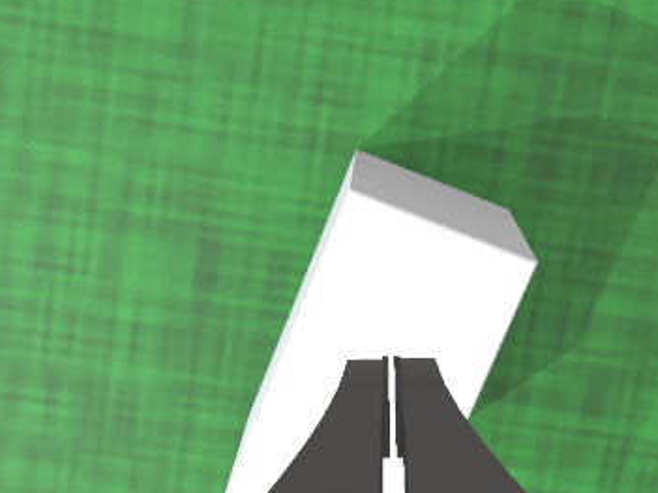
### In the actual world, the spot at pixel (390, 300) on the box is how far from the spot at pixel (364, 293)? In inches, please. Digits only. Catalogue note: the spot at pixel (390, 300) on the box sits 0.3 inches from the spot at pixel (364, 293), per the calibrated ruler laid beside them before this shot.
0.3

